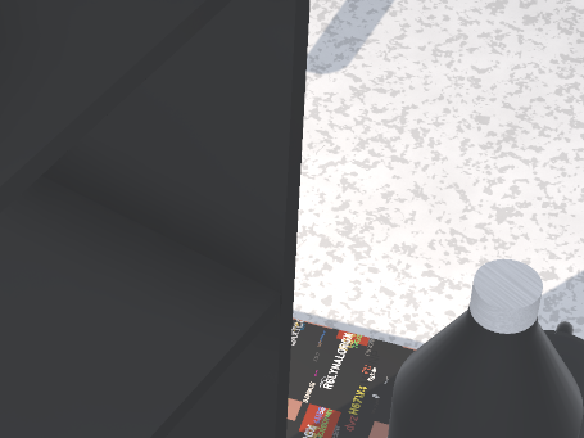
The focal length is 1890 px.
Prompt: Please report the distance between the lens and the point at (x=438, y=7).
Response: 58 inches

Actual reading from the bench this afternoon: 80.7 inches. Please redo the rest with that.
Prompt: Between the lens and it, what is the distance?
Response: 80.7 inches

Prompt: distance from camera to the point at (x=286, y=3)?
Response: 35.5 inches

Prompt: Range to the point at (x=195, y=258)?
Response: 41.6 inches

